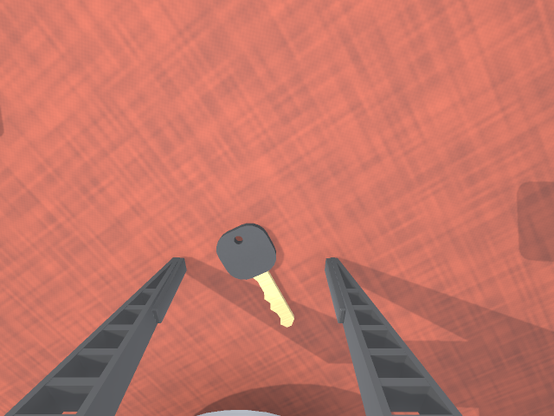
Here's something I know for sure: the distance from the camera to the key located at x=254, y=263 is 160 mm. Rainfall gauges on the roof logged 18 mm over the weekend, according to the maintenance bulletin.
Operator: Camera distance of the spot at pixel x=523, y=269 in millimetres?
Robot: 164 mm
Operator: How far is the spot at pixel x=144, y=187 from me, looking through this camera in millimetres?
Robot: 152 mm
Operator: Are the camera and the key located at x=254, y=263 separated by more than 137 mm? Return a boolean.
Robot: true
